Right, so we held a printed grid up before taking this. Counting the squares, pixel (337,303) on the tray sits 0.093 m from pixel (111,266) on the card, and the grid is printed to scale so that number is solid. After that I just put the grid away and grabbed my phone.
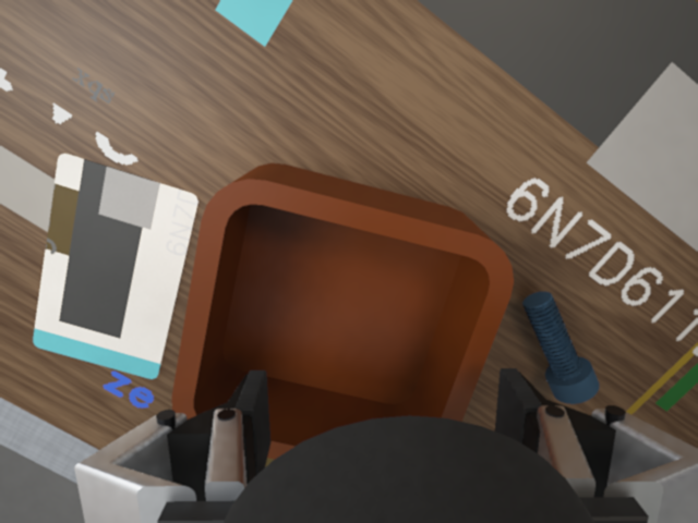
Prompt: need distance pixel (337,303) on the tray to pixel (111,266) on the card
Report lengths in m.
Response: 0.093 m

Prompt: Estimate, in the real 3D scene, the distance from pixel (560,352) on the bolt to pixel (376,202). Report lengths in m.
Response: About 0.099 m

